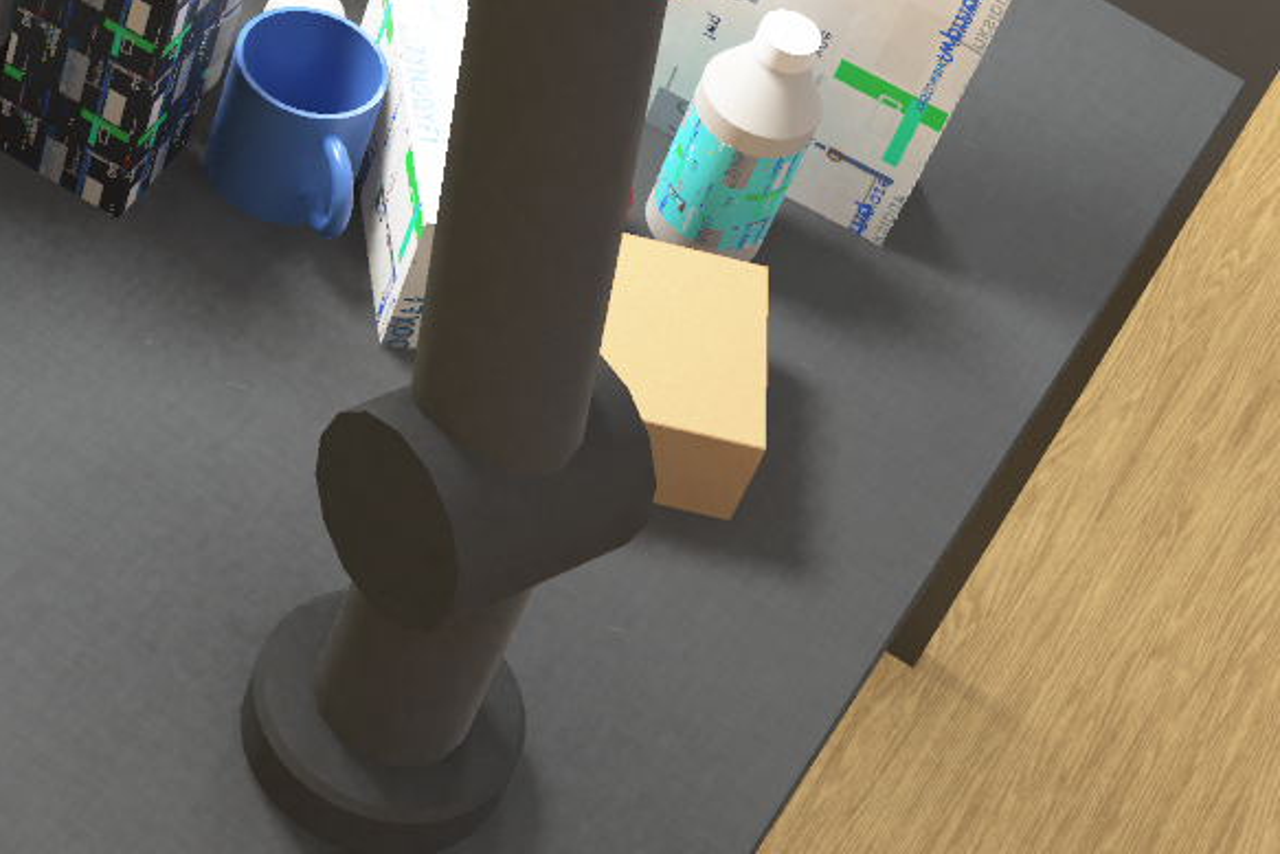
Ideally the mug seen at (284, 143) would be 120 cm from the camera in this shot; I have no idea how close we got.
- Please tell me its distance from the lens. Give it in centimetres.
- 160 cm.
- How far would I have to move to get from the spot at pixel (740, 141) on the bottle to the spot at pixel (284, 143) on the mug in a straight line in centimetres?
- 22 cm.
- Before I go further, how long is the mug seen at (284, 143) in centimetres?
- 11 cm.
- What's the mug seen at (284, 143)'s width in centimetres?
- 7 cm.
